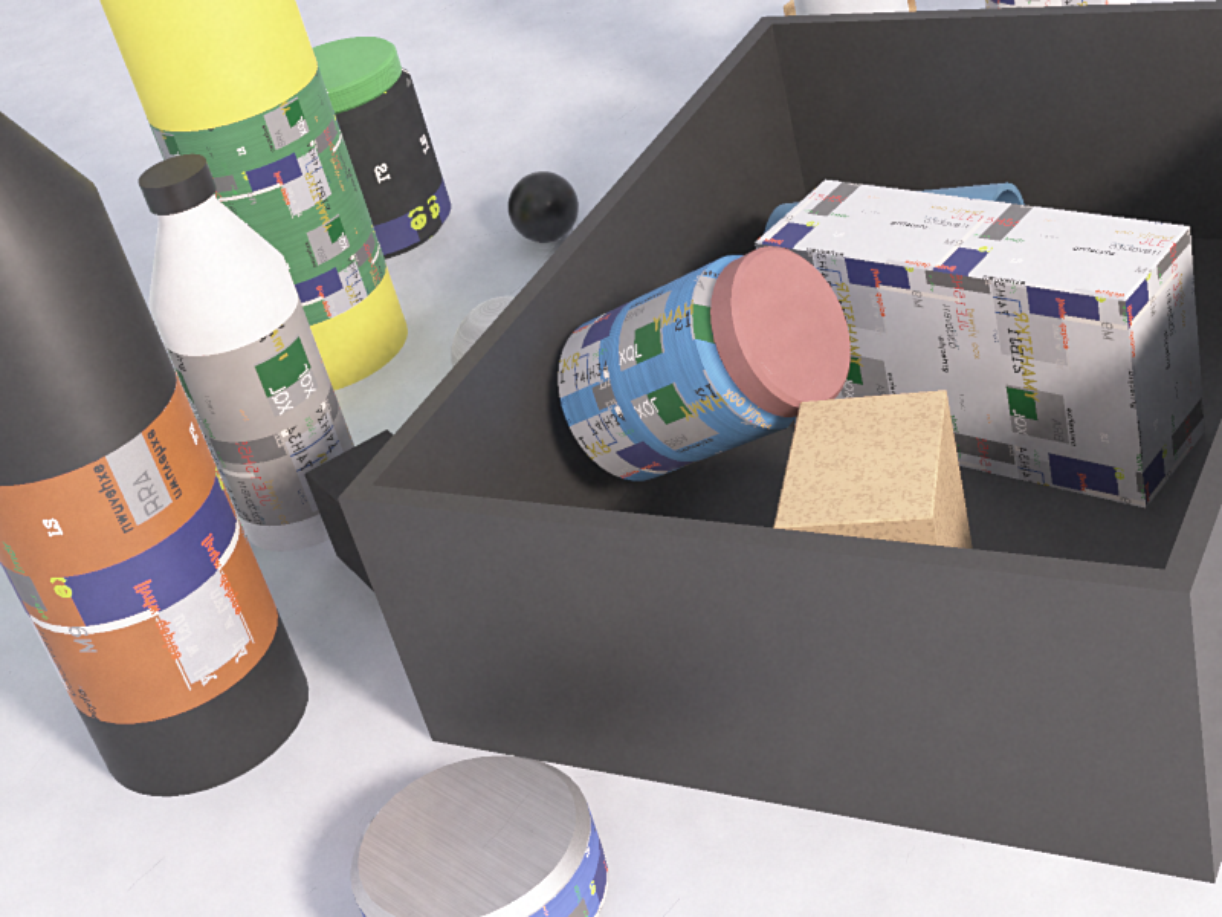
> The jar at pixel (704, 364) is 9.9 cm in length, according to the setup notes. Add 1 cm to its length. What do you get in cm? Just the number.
10.9
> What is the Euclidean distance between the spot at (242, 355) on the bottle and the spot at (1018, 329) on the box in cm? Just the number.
27.5
